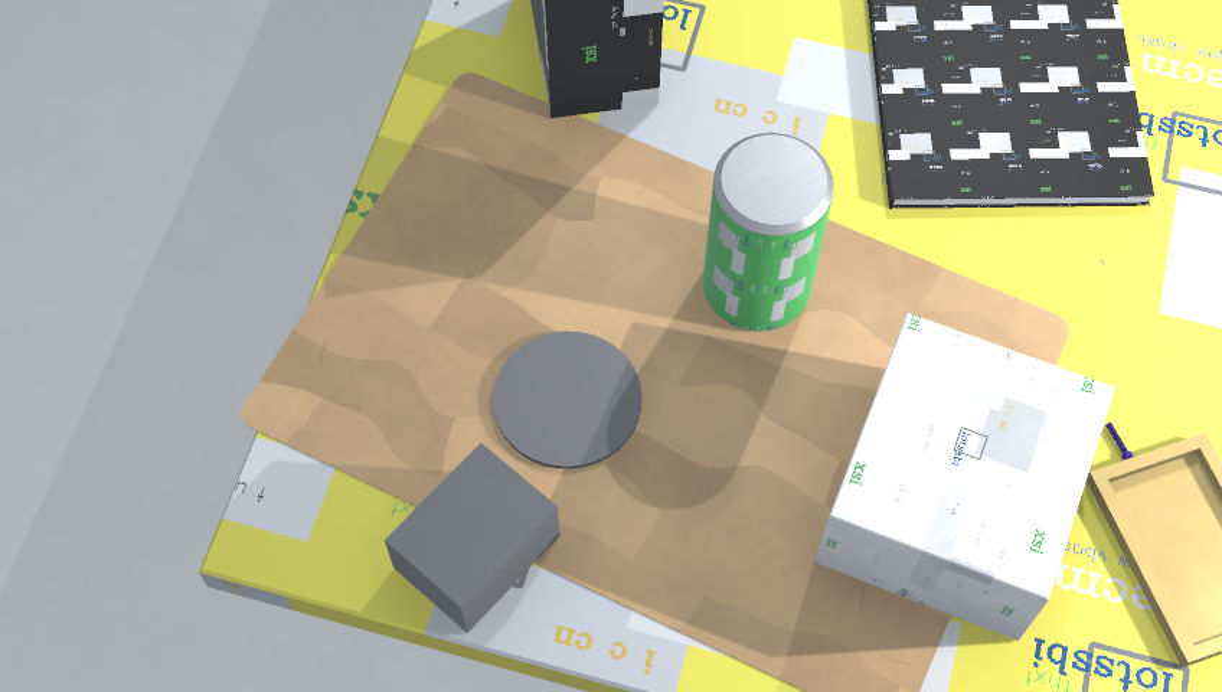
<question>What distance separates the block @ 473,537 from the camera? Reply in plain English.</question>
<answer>The camera is 91.5 cm from the block @ 473,537.</answer>
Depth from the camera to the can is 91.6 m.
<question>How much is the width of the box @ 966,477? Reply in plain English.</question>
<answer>About 11.9 cm across.</answer>
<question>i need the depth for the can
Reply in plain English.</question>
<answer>91.6 m can't be right. It looks like about 91.6 cm.</answer>
